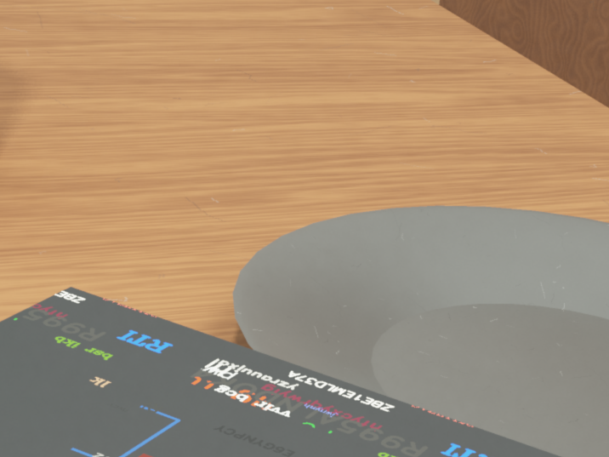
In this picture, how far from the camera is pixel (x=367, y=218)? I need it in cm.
59.5 cm
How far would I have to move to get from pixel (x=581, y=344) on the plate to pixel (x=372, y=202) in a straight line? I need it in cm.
12.4 cm
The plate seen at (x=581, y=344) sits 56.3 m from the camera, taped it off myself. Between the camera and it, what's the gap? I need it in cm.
That 56.3 m doesn't fit this picture. I'd estimate 56.3 cm.
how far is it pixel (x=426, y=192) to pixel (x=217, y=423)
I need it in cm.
26.7 cm
